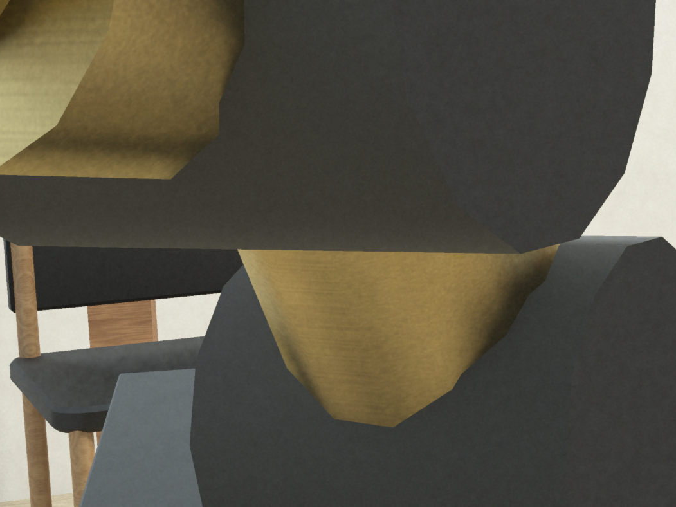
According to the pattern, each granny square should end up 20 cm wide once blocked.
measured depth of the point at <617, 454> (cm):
47.1
